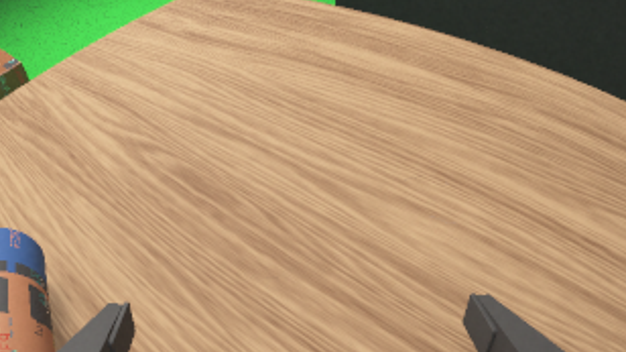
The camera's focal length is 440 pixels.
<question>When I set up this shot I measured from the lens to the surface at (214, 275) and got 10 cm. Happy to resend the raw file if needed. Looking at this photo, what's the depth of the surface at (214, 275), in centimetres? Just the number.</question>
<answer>10</answer>
